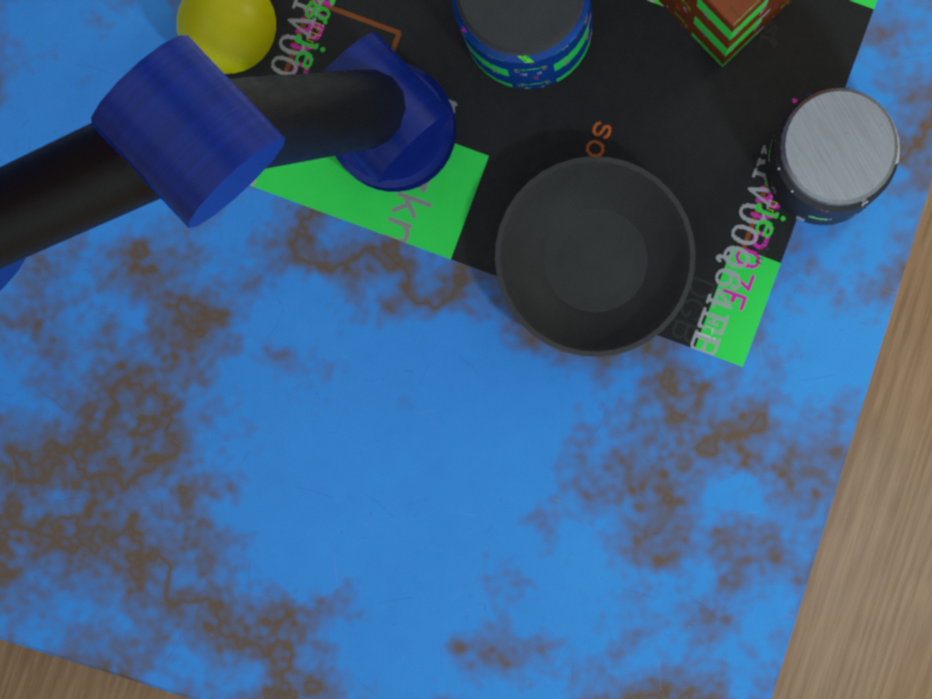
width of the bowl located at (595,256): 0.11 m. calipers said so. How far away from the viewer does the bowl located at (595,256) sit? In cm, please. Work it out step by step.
Actual size ~ 11.0 cm (given)
Opposite edges: (506, 300), (683, 212)
Size in pixels = sqrt((683 - 506)**2 + (300 - 212)**2) = 198 px
Focal length ~ 2680 px
Depth = focal length * actual size / size in pixels = 2680 * 11.0 / 198 = 148.9 cm
